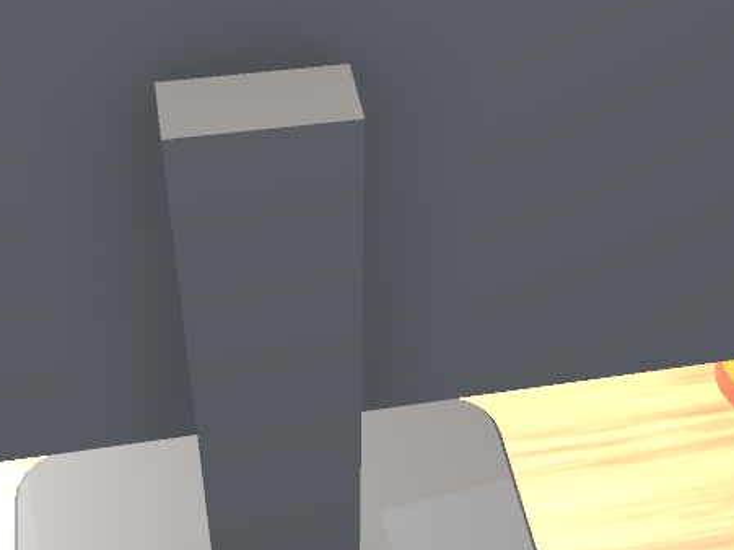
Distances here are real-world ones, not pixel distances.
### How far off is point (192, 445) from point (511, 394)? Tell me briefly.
Roughly 15.4cm.

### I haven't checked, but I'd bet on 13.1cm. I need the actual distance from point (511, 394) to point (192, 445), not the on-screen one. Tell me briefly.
Roughly 15.4cm in a straight line.

